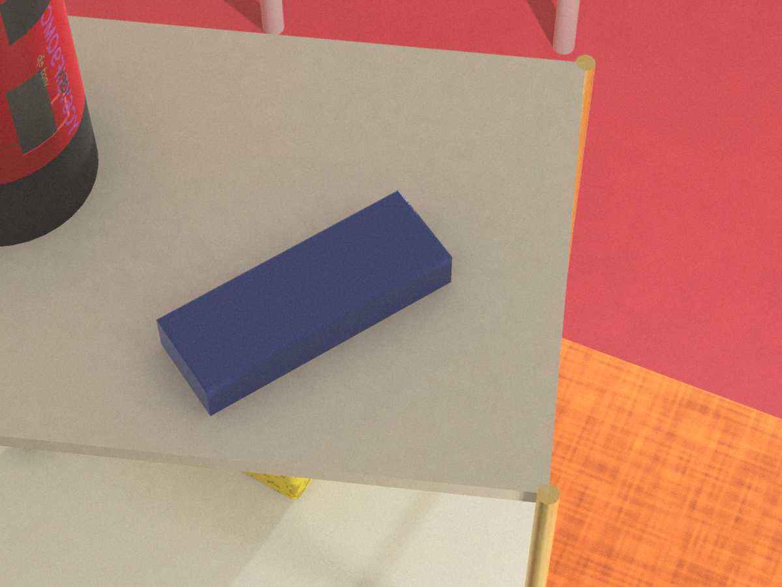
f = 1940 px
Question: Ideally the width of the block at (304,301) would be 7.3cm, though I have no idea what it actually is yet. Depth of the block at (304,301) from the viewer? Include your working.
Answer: Physical size ~ 4.0 cm
Edge pixels: (280, 253), (332, 347)
Size in the image = sqrt((332 - 280)**2 + (347 - 253)**2) = 107 px
Depth = focal length * physical size / size in the image = 1940 * 4.0 / 107 = 72.5 cm
